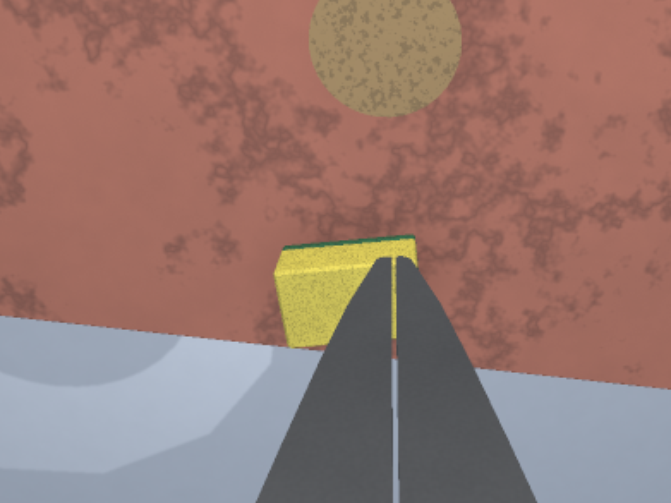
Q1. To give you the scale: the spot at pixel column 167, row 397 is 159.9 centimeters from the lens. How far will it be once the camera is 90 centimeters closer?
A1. That comes to 69.9 centimeters.

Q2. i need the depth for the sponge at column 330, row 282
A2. Depth: 42.8 centimeters.

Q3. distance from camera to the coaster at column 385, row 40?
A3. 38.1 centimeters from the camera.

